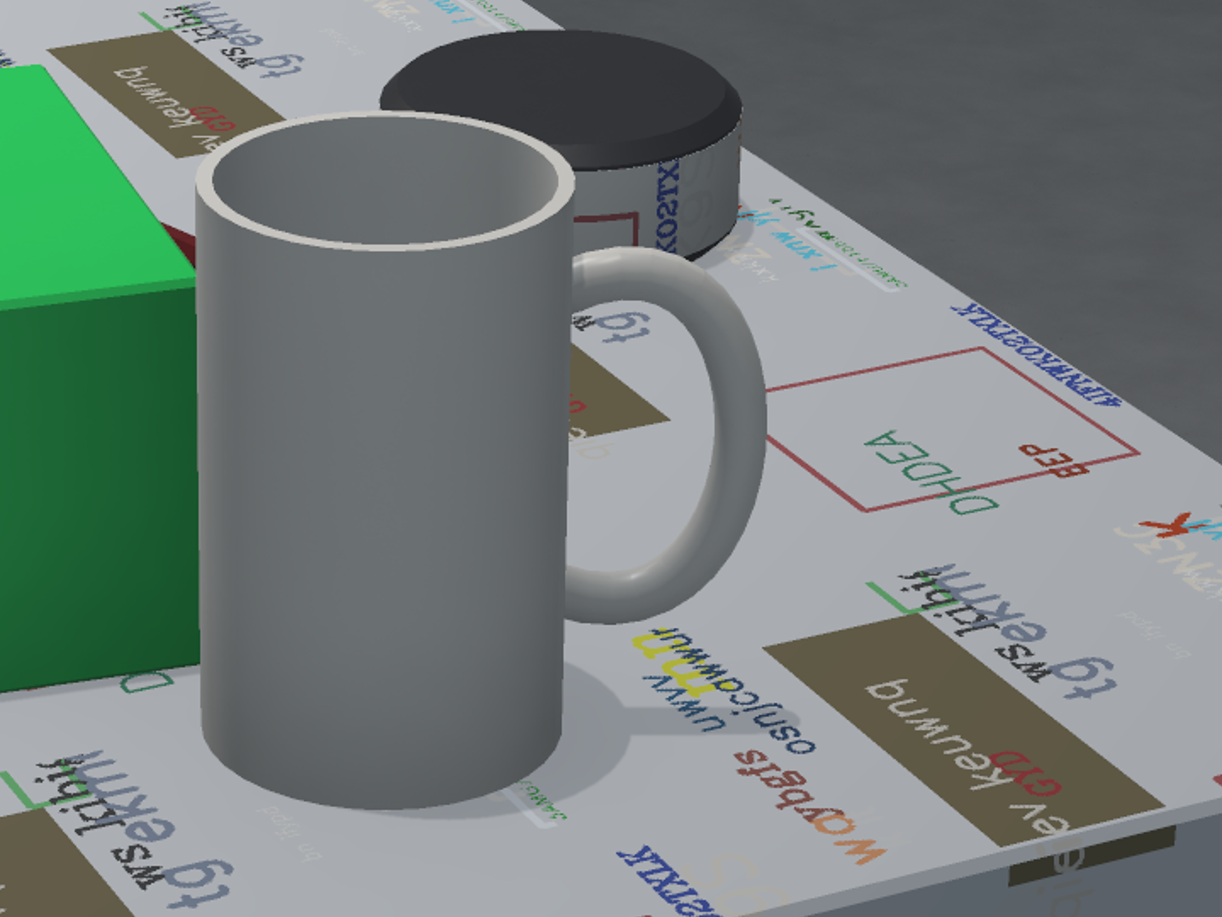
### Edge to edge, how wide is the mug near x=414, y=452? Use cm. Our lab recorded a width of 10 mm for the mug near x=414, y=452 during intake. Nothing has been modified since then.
It looks closer to 10.4 cm, so I'd double-check that 10 mm.

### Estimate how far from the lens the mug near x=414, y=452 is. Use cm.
83.4 cm

